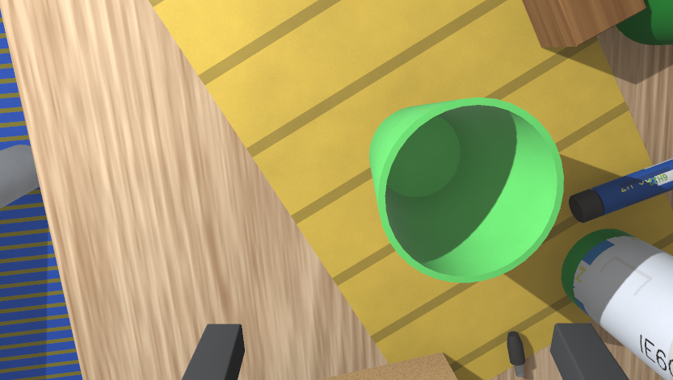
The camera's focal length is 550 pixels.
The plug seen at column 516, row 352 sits 351mm from the camera.
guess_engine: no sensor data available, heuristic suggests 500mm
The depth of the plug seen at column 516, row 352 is 351mm.
